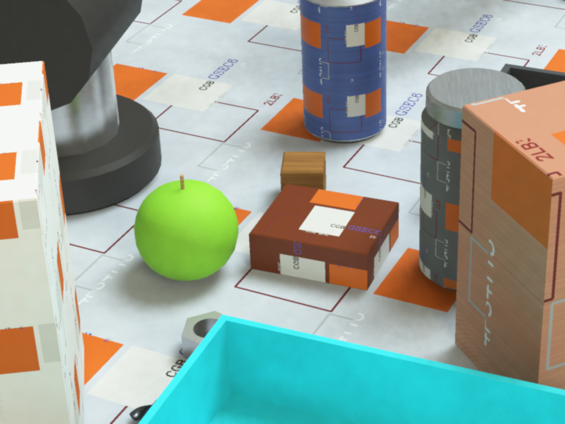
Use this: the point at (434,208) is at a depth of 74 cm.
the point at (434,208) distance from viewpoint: 74 cm
